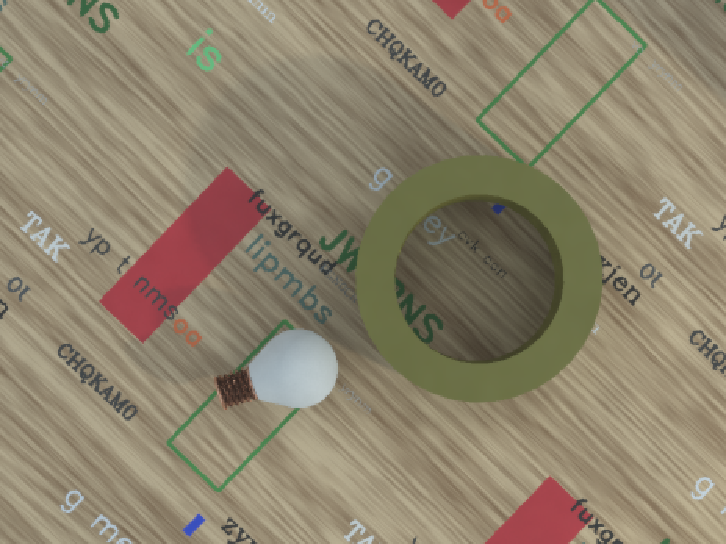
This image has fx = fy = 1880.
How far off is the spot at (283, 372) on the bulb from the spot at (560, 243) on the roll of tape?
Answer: 13.9 centimeters
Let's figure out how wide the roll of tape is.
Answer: 11 centimeters
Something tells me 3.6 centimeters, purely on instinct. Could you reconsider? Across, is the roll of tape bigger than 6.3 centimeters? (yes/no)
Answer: yes
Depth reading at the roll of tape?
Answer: 84.3 centimeters
